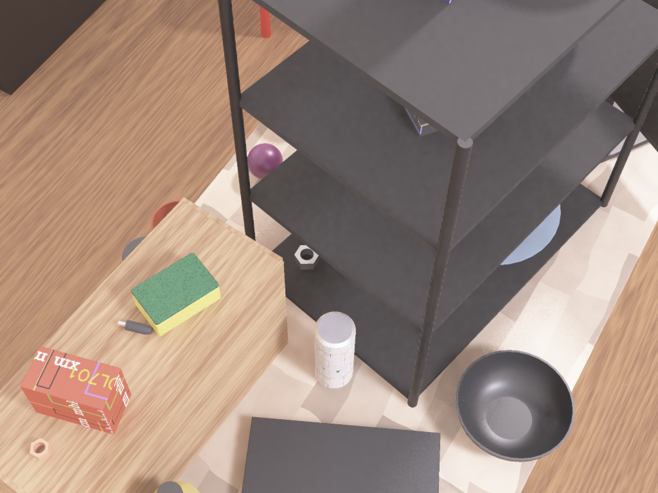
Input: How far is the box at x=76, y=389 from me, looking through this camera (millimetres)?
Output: approx. 1054 millimeters
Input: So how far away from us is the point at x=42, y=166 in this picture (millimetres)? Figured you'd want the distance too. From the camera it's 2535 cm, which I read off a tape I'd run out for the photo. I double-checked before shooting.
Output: I think there's been a mix-up: it looks like 2535 millimeters, not 2535 cm.
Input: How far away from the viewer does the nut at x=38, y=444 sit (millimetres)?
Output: approx. 1091 millimeters
